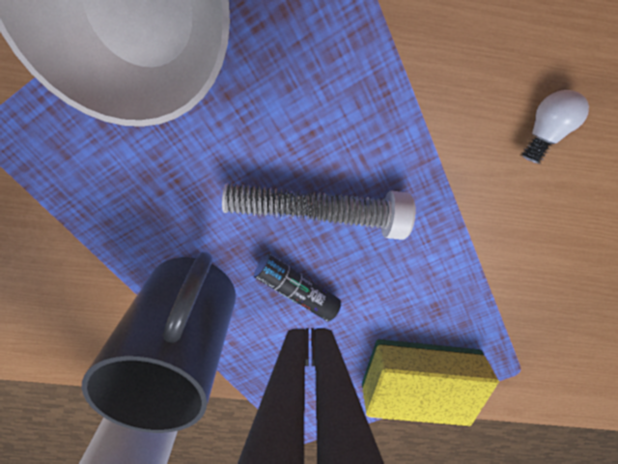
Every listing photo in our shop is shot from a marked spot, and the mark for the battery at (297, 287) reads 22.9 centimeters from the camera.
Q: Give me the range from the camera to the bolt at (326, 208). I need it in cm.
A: 19.7 centimeters
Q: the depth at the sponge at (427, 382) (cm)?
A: 25.7 centimeters
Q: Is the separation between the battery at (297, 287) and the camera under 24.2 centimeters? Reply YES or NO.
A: YES
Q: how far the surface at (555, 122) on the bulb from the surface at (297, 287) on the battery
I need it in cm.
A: 17.1 centimeters
